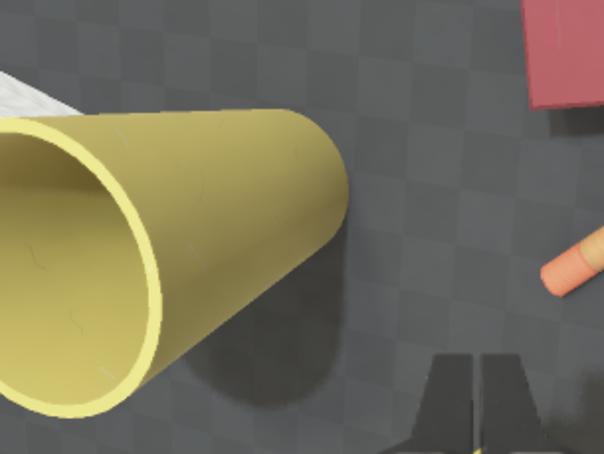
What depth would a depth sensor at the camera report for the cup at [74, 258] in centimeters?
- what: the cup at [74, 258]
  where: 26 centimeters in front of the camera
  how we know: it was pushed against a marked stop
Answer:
26 centimeters
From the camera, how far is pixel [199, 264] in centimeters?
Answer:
20.9 centimeters
